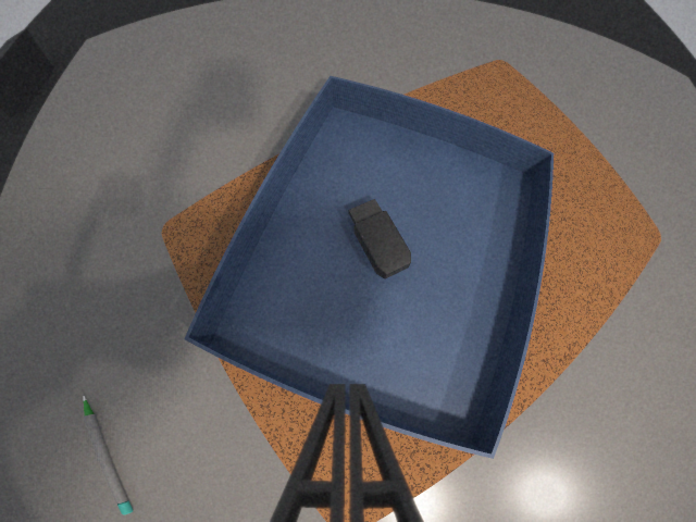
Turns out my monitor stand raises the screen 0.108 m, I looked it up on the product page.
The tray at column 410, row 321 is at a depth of 0.216 m.
